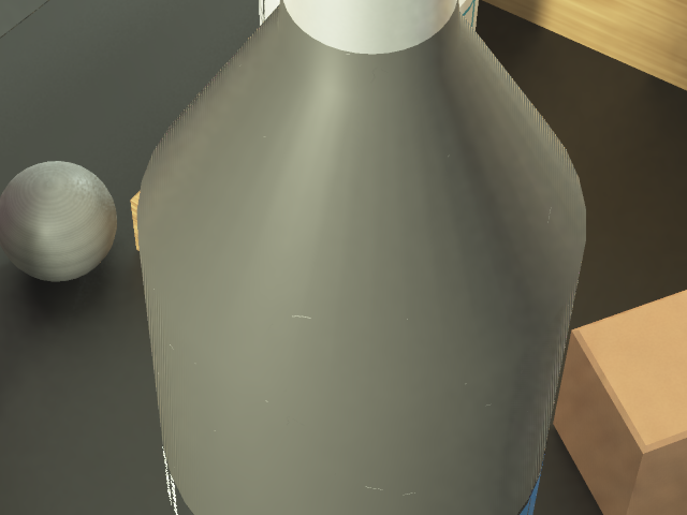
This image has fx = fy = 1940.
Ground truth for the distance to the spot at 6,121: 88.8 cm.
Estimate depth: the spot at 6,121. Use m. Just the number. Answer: 0.888
